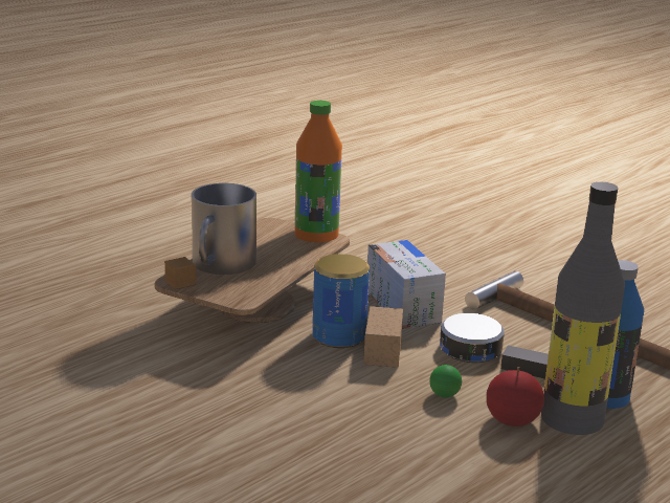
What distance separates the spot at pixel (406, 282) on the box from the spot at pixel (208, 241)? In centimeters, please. 28 centimeters
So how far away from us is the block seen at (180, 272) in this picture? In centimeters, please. 149 centimeters
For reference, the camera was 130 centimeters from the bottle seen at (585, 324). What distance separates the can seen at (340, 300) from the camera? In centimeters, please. 150 centimeters
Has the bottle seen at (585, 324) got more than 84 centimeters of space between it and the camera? yes
